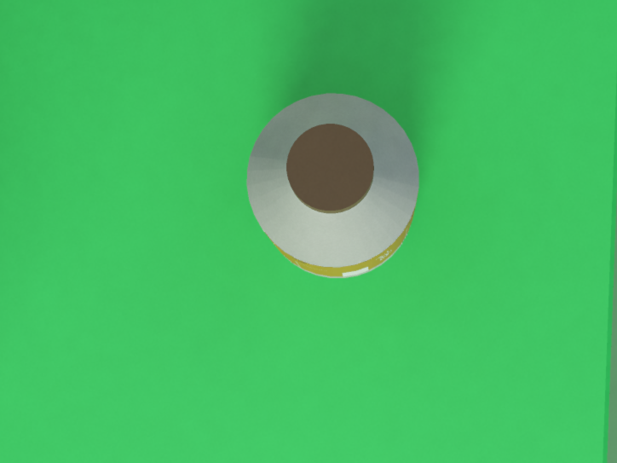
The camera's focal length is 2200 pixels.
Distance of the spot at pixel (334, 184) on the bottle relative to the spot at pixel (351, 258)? I get 4.9 cm.
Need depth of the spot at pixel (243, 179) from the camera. I'd say 90.2 cm.
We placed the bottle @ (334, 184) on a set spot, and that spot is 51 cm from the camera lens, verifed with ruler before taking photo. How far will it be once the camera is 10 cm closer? Going by the figure you gave, it's 41 cm.
